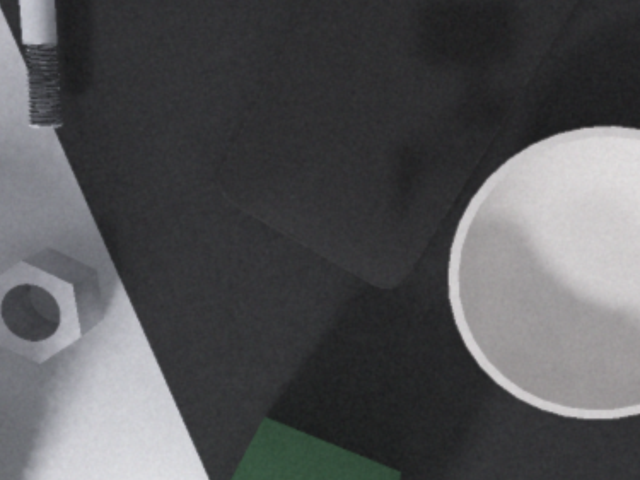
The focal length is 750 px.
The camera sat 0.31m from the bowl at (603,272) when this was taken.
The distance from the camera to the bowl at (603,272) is 0.31m.
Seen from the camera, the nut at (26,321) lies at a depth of 0.363m.
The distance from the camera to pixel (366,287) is 0.338m.
